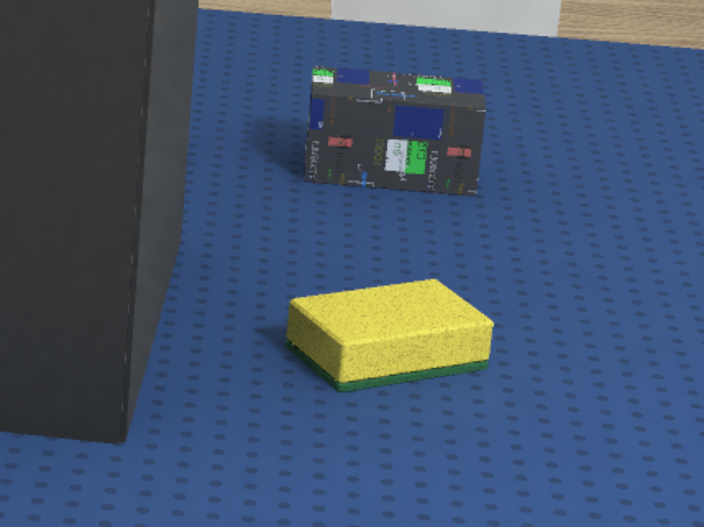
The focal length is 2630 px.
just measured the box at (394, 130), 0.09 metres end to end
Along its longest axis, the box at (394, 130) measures 0.09 metres.
